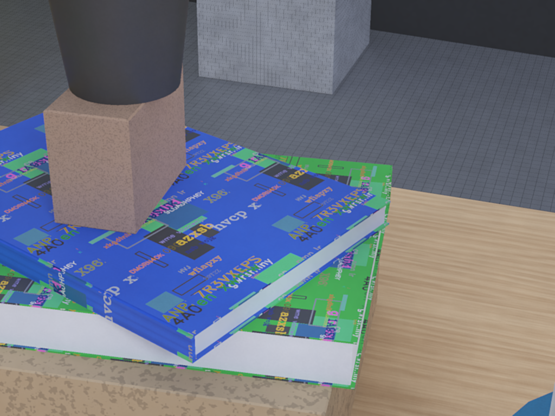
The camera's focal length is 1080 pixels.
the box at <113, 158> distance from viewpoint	0.491 meters
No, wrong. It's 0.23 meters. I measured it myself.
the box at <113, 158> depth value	0.23 meters
